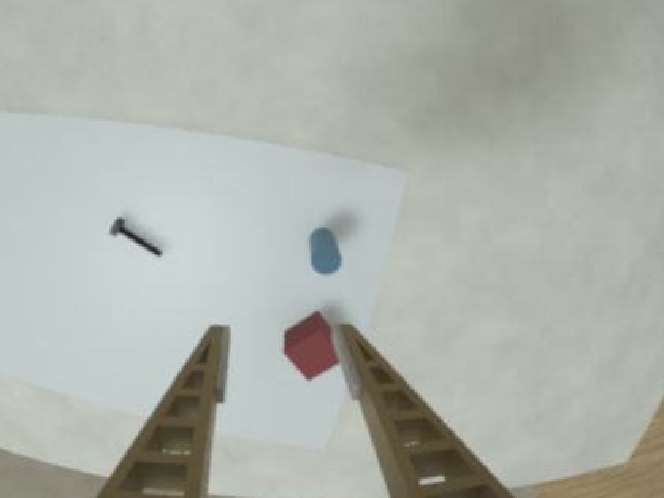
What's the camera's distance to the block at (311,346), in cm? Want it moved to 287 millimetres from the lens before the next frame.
~28.2 cm
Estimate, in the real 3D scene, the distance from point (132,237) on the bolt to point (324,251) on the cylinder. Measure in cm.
~13.6 cm
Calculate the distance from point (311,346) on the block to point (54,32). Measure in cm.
~29.7 cm
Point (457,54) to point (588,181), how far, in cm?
~15.1 cm
